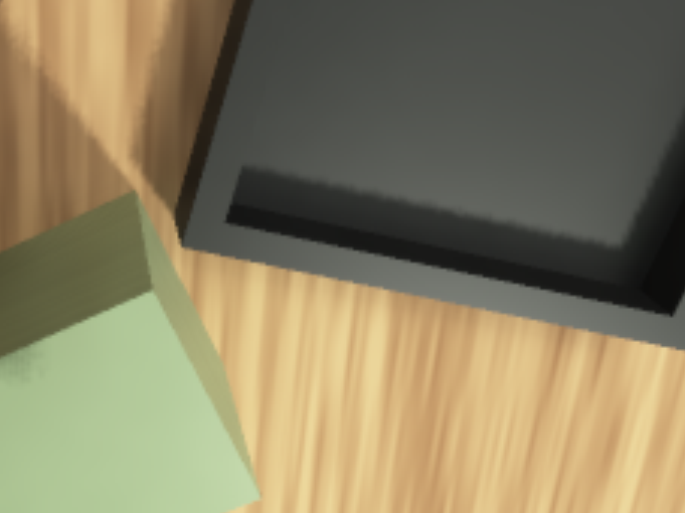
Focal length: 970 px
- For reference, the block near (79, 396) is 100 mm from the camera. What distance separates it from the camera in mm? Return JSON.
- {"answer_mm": 100}
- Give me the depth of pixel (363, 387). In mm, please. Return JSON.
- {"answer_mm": 143}
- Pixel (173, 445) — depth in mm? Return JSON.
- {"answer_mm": 105}
